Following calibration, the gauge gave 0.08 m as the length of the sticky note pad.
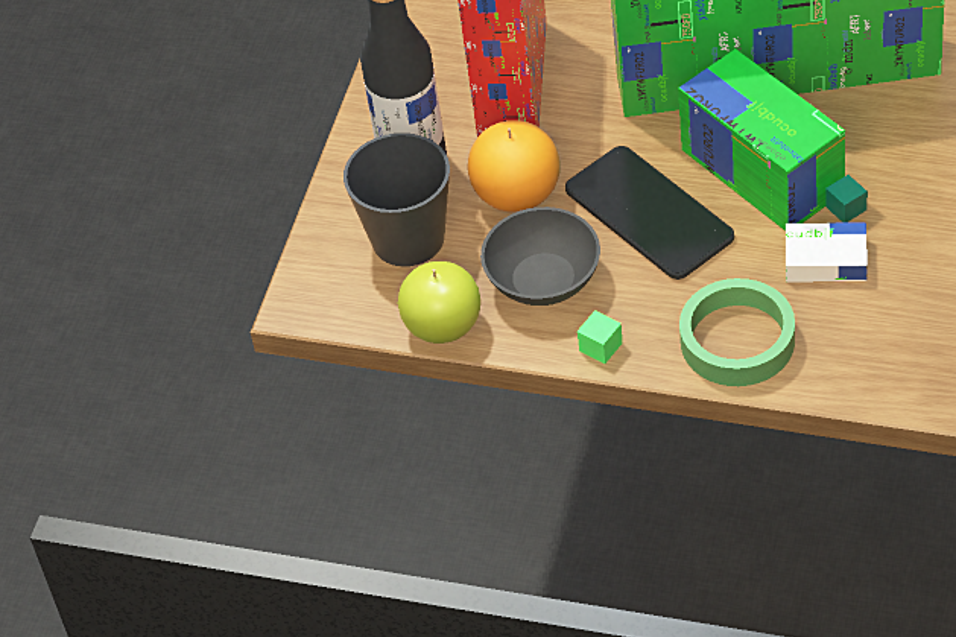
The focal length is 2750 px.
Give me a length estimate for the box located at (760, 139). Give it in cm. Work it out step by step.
Distance from the camera: about 234.3 cm
Edge pixels: (689, 82), (824, 188)
Apparent span = sqrt((824 - 689)^2 + (188 - 82)^2) = 172 px
Real span = distance from the camera * apparent span / focal length = 234.3 * 172 / 2750 = 14.7 cm
